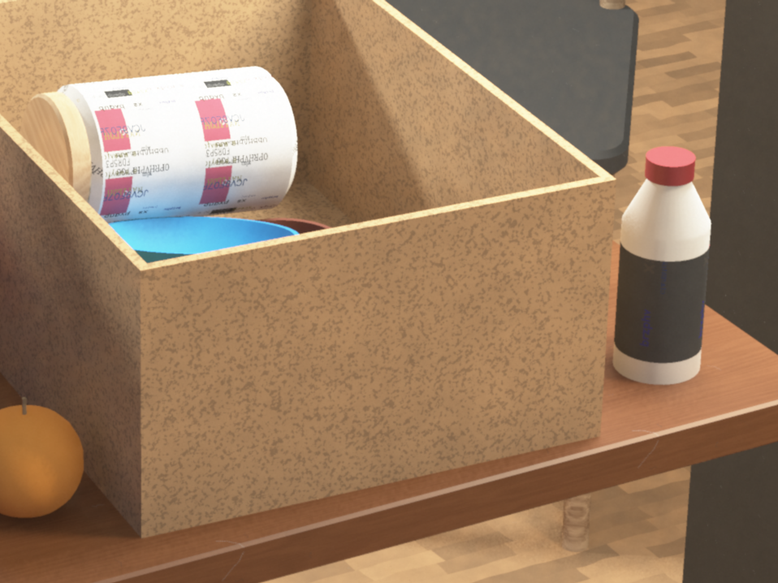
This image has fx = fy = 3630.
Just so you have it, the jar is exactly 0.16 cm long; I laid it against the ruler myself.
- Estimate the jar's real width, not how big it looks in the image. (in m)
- 0.09 meters
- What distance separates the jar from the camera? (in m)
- 2.2 meters
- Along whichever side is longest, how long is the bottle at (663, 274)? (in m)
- 0.15 meters
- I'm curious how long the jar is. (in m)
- It looks closer to 0.16 meters, so I'd double-check that 0.16 cm.
